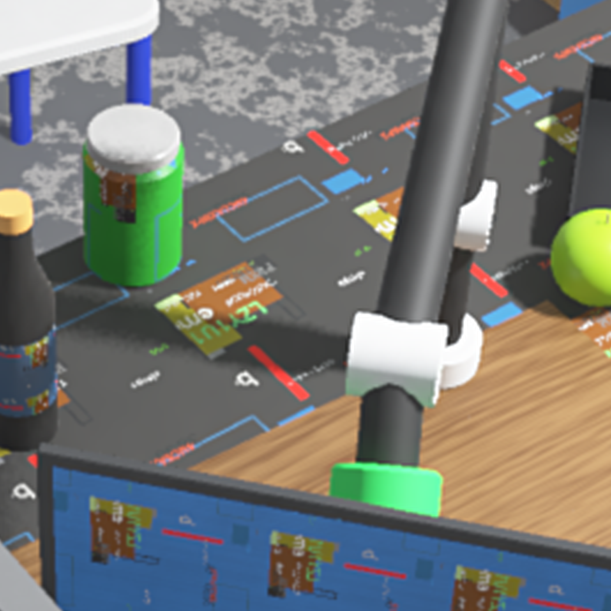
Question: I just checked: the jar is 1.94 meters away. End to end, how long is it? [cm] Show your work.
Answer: Distance from the camera = 194.0 cm (your figure)
Edge pixels: (132, 104), (132, 284)
Size in pixels = 284 - 104 = 180 px
Focal length: about 2330 px
True size = distance from the camera * size in pixels / focal length = 194.0 * 180 / 2330 = 15.0 cm
